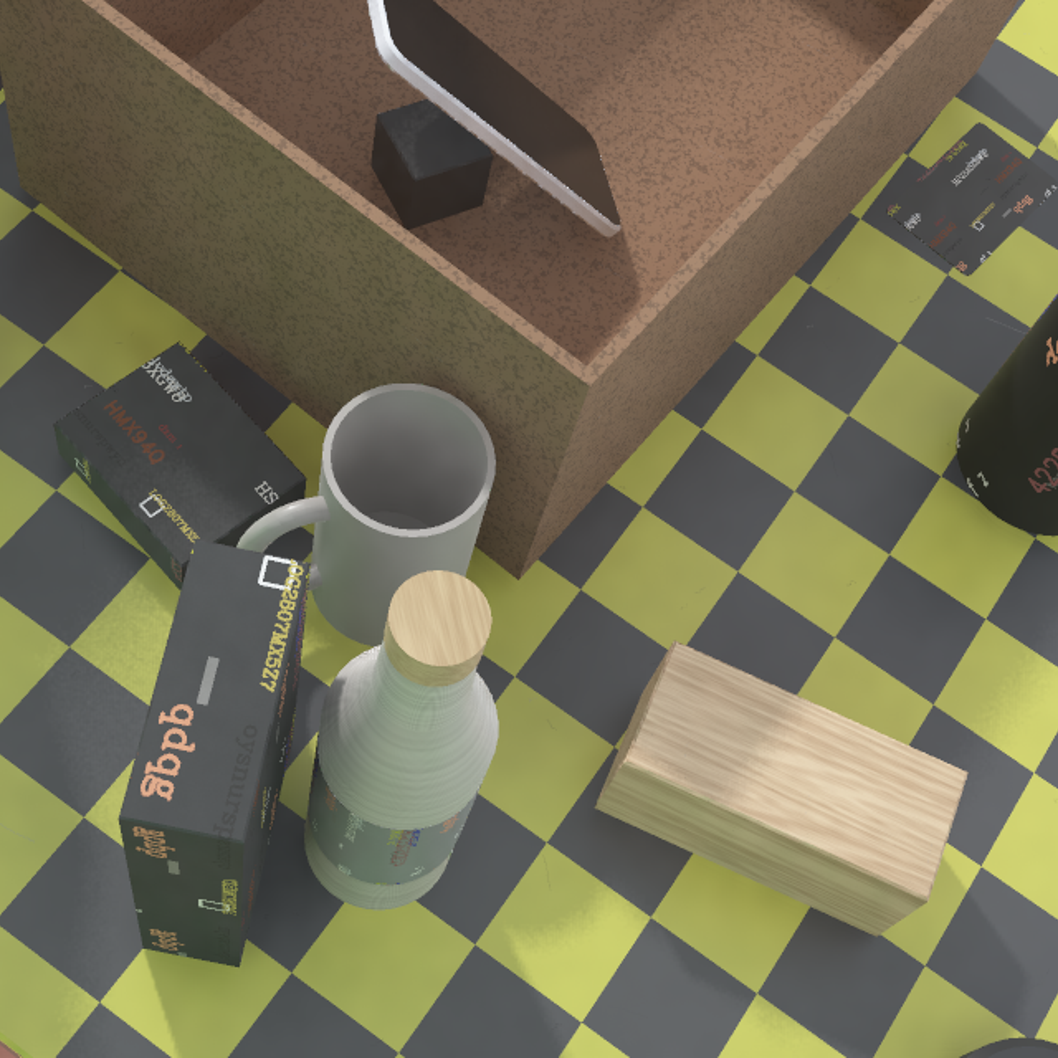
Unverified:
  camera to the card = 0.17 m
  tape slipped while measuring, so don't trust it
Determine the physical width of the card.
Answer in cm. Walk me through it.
Depth ~ 90.4 cm
Edge pixels: (937, 163), (1008, 234)
Size in pixels = sqrt((1008 - 937)**2 + (234 - 163)**2) = 100 px
Focal length ~ 1760 px
Real size = depth * size in pixels / focal length = 90.4 * 100 / 1760 = 5.1 cm
